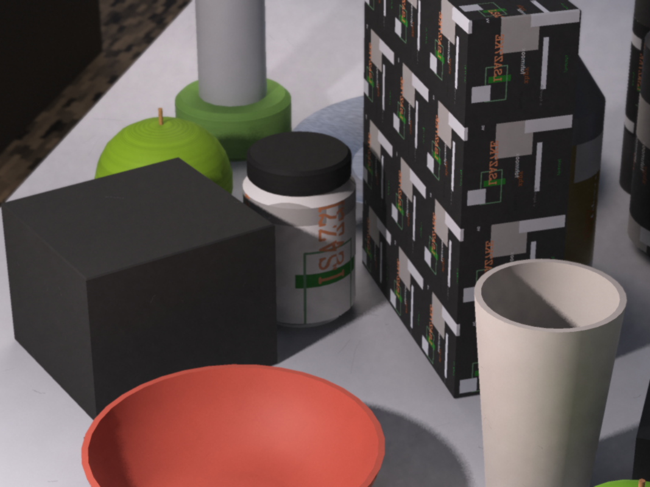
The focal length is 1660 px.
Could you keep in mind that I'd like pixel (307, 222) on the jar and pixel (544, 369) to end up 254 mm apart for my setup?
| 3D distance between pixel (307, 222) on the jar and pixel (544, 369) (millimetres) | 214 |
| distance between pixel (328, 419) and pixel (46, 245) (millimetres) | 168 |
